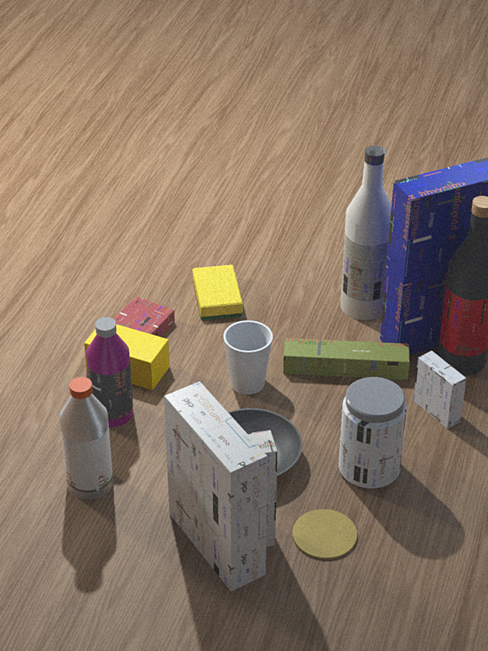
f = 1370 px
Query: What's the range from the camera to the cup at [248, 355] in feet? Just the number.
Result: 6.7
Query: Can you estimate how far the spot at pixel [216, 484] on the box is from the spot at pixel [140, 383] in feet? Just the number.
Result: 1.4
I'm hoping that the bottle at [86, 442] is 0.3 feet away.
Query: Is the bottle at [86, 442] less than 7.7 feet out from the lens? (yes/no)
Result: Yes
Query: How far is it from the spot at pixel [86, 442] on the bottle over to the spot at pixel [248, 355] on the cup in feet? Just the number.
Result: 1
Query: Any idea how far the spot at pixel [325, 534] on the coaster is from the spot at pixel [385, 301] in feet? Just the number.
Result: 1.4
